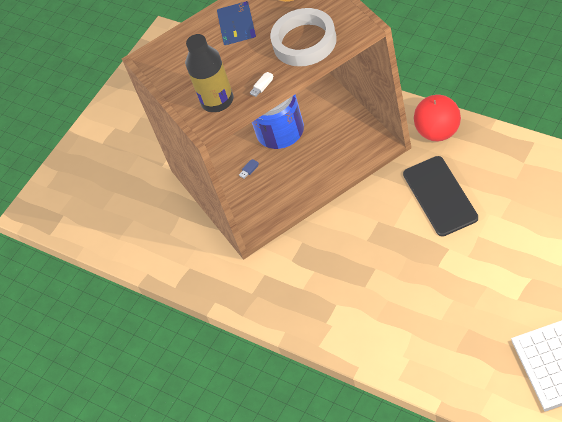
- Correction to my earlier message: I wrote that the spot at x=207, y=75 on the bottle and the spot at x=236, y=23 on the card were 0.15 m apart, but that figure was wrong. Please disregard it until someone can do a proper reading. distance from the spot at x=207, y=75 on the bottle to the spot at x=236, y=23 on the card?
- 0.2 m or so.
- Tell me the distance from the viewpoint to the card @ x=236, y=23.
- I'd estimate 1.97 m.
